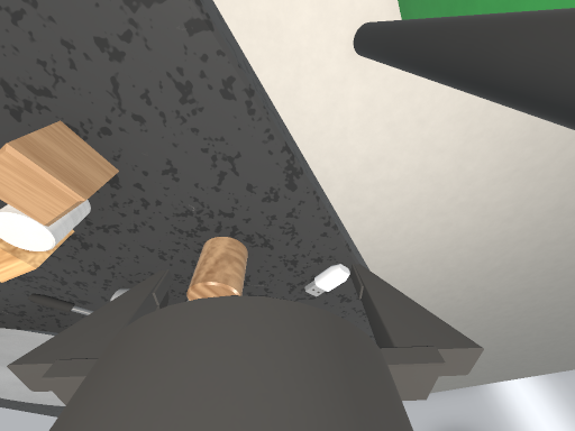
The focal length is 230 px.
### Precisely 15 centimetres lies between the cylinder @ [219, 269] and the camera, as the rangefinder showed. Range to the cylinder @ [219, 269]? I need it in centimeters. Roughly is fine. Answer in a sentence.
Relative to the camera, the cylinder @ [219, 269] sits at a depth of 15 centimetres.

